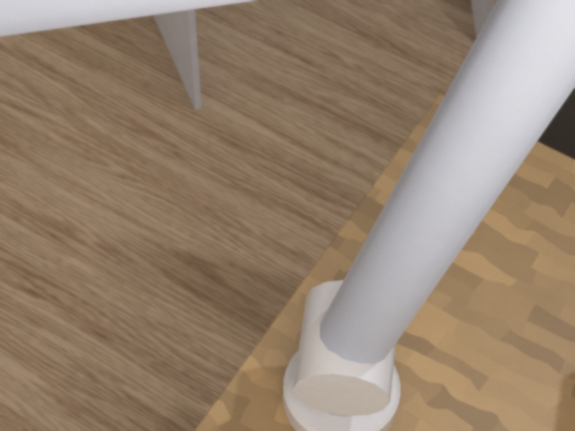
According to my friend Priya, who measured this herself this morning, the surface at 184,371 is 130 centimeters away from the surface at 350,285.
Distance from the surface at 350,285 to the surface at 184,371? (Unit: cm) No need to estimate: it's 130cm.
